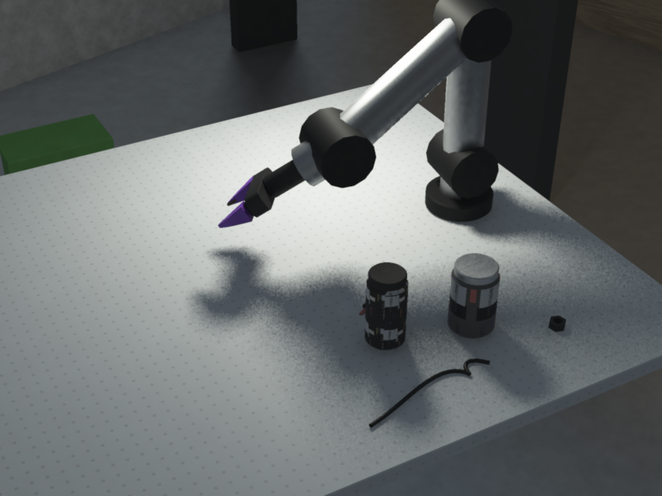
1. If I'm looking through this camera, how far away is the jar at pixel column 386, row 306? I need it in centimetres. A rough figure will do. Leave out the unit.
170
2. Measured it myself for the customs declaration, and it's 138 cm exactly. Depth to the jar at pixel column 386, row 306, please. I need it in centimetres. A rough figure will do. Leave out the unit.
138
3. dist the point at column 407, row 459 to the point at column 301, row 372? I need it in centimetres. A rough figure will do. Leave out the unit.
20
